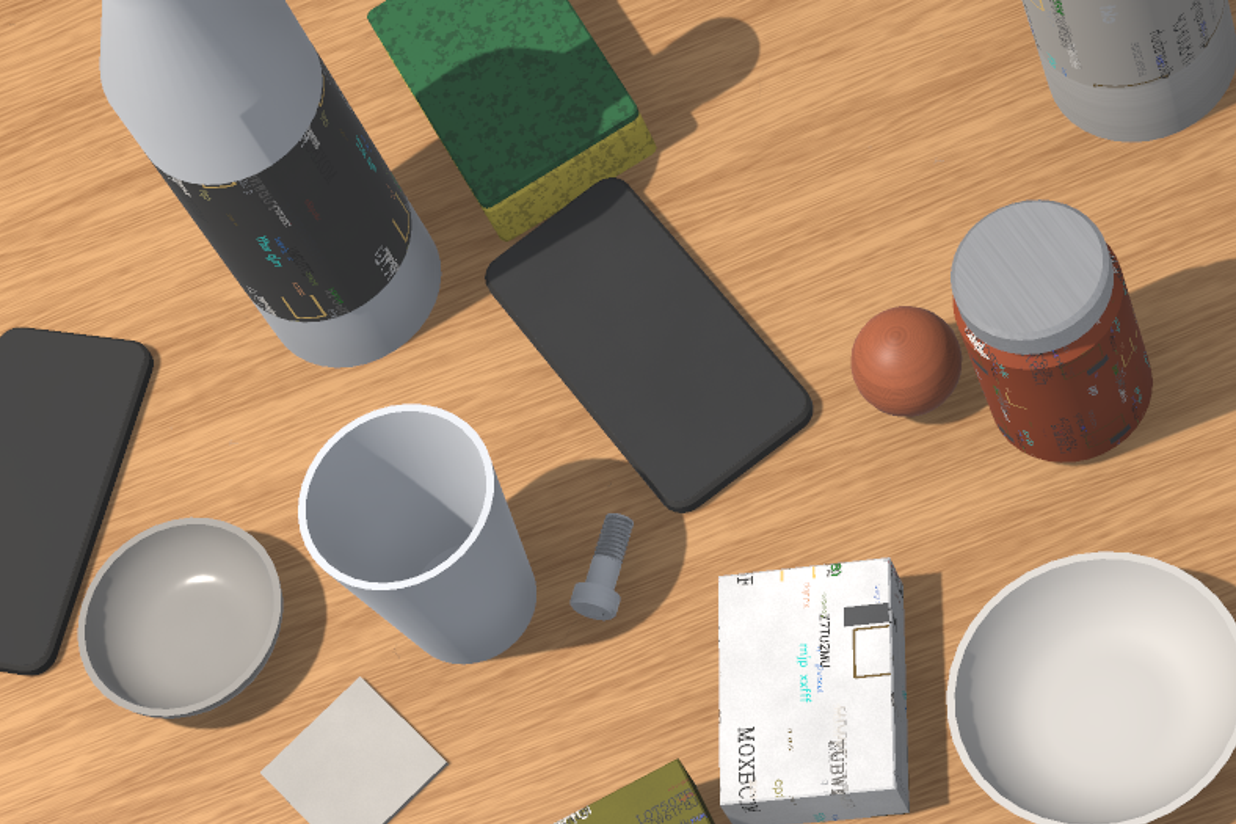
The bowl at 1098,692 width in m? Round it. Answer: 0.1 meters
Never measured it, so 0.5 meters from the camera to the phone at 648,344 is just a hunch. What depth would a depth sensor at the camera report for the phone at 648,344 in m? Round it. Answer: 1.5 meters
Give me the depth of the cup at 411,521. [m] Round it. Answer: 1.5 meters
